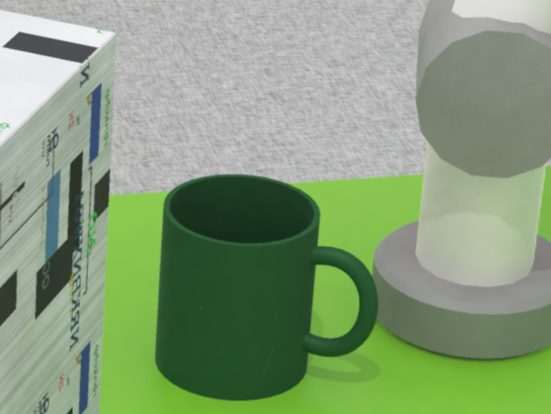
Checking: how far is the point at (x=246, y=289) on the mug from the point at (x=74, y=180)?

27.5 centimeters

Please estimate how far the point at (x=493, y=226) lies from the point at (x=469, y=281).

3.5 centimeters

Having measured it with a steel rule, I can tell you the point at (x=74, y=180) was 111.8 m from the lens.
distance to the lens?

Roughly 111.8 centimeters. The 111.8 m figure must have the wrong number or unit.

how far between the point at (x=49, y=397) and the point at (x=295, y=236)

26.8 centimeters

